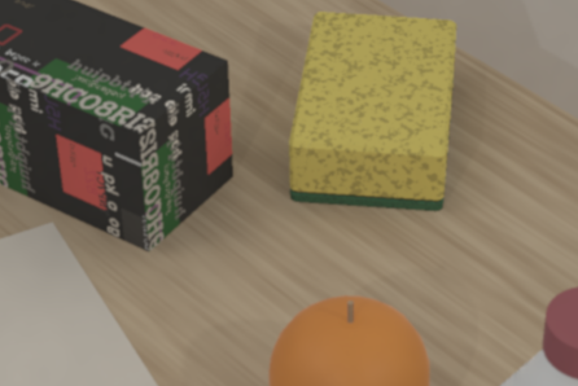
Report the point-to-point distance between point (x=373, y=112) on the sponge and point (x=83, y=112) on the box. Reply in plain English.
A string stretched from point (x=373, y=112) on the sponge to point (x=83, y=112) on the box would measure 5.6 inches.
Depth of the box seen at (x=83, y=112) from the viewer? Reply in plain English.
The camera sees the box seen at (x=83, y=112) at a depth of 30.4 inches.
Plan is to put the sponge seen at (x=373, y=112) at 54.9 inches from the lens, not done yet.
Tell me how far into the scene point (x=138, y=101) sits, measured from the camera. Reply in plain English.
Relative to the camera, point (x=138, y=101) sits at a depth of 30.5 inches.
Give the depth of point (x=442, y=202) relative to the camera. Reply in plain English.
Point (x=442, y=202) has a depth from the camera of 32.3 inches.
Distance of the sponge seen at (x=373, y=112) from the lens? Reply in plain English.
In camera coordinates, the sponge seen at (x=373, y=112) has a depth of 32.5 inches.
